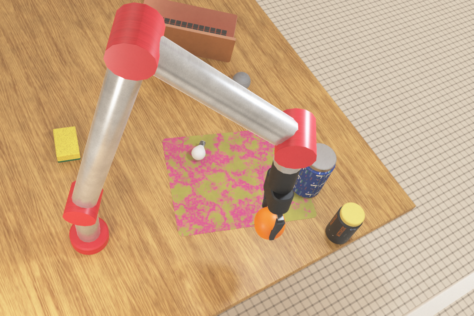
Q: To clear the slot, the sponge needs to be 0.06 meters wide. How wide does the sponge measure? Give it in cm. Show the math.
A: Distance ~ 134.5 cm
Opposite edges: (55, 146), (78, 142)
Span in pixels = sqrt((78 - 55)**2 + (146 - 142)**2) = 23 px
Focal length ~ 510 px
Real span = distance * span in pixels / focal length = 134.5 * 23 / 510 = 6.1 cm
